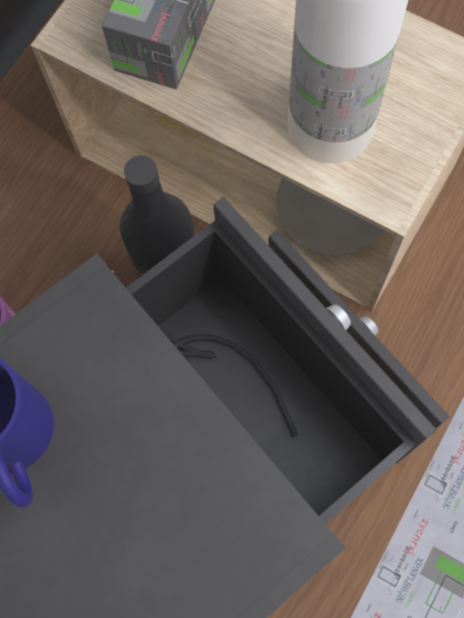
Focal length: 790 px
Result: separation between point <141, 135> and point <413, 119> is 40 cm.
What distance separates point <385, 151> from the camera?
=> Around 80 cm
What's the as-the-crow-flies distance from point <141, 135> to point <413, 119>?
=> 40 cm
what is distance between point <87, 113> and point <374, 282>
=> Around 42 cm
